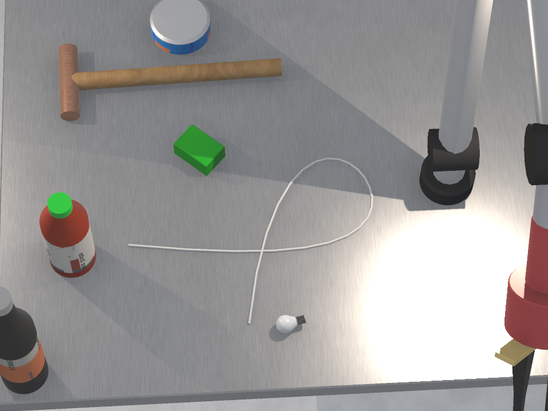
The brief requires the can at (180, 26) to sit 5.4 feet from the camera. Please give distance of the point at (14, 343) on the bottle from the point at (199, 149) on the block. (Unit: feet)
1.3 feet
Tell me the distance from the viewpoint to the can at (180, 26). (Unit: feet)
7.3 feet
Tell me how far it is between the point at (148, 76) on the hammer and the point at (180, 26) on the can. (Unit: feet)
0.3 feet
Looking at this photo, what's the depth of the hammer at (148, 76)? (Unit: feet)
7.2 feet
